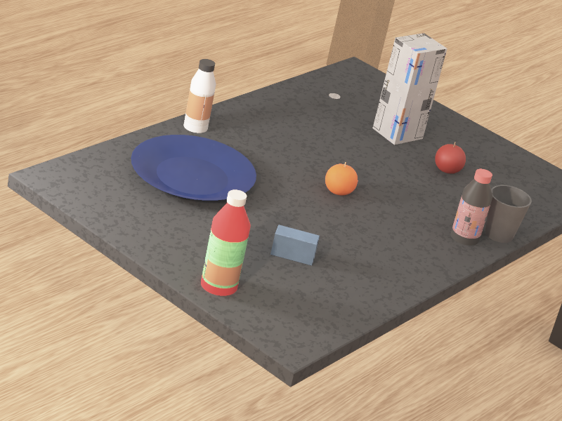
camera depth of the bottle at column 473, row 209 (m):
2.66
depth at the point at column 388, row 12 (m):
5.15
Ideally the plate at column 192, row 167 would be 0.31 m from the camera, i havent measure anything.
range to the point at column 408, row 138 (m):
3
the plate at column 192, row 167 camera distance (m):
2.75
